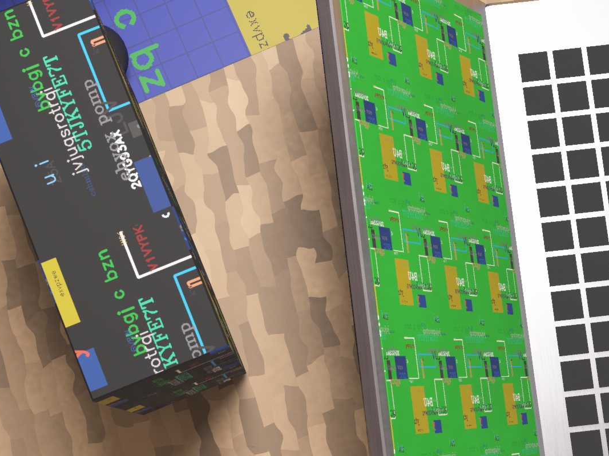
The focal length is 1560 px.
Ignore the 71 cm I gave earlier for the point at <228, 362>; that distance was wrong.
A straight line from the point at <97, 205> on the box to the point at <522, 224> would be 28.8 cm long.
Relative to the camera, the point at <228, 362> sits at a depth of 72.1 cm.
